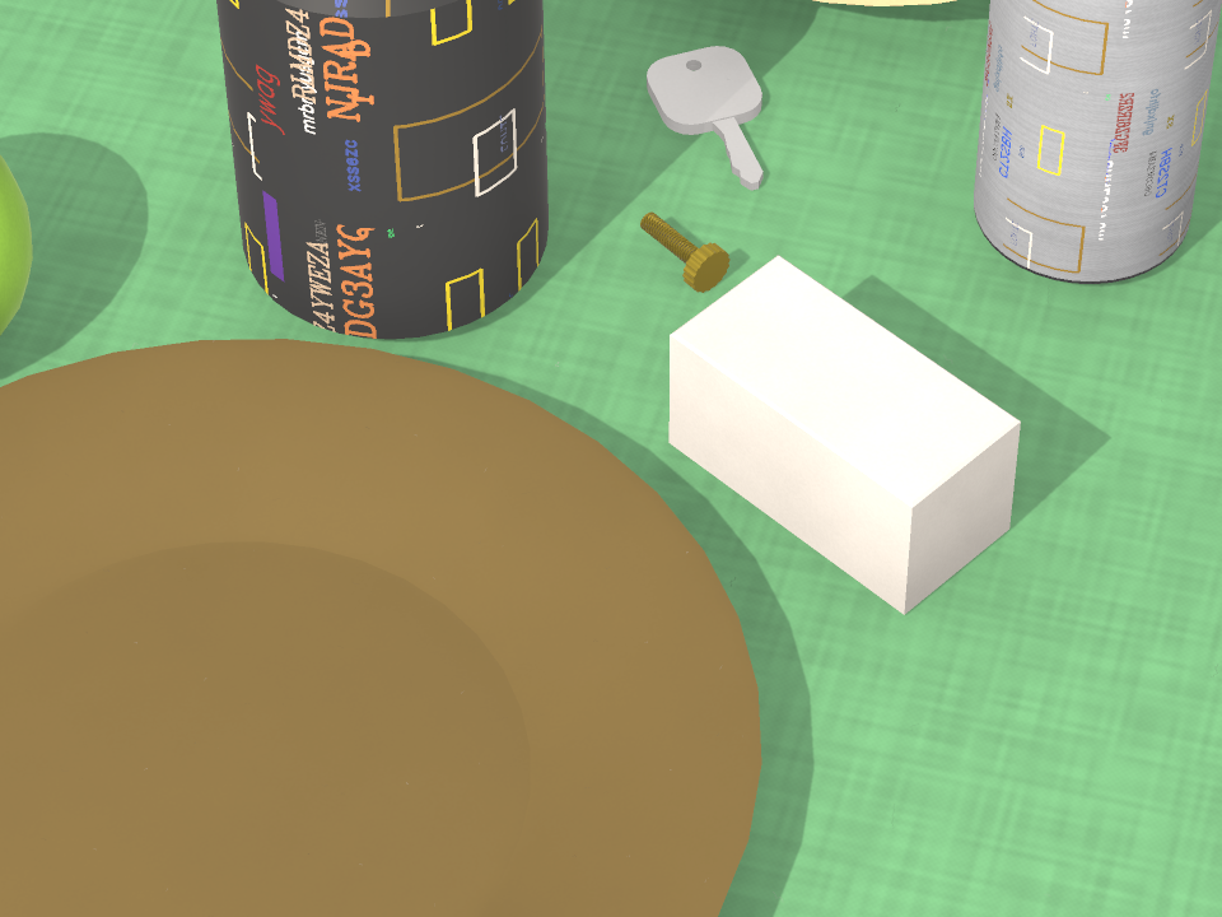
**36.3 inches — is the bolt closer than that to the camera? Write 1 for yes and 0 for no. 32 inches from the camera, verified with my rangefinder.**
1

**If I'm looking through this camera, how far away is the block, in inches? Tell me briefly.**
Depth: 29.5 inches.

